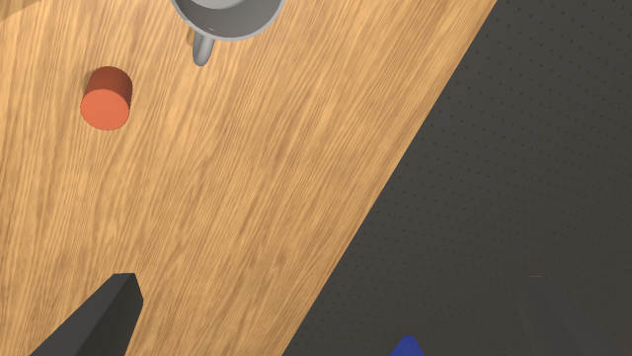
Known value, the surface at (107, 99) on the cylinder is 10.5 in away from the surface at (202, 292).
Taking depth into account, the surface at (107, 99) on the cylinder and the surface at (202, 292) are 10.5 in apart.
